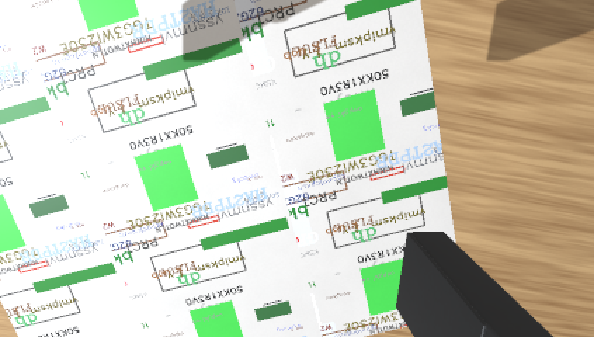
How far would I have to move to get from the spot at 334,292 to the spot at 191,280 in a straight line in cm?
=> 6.7 cm
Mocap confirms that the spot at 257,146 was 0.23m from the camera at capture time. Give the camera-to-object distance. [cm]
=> 23 cm
